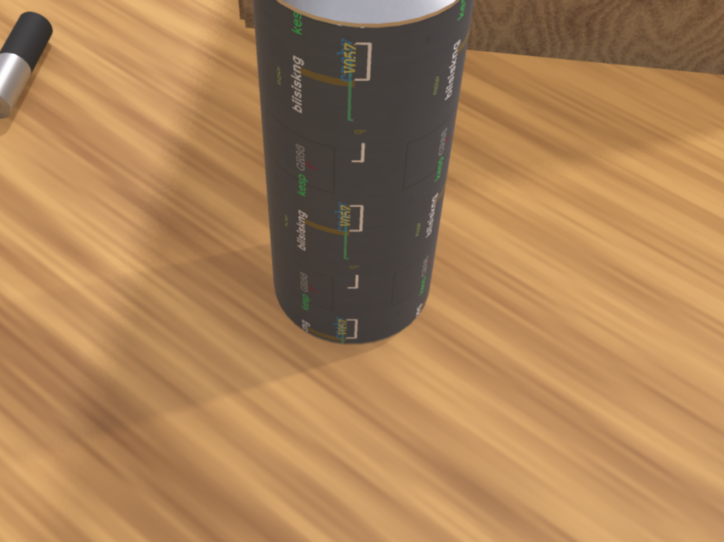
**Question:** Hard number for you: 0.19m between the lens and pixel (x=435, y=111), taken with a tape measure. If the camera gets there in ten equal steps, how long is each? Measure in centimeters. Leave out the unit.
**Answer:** 1.9

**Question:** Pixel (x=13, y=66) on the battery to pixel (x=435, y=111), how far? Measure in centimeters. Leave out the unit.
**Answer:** 17.7

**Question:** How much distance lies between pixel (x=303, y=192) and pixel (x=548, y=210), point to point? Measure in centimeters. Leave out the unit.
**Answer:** 10.8

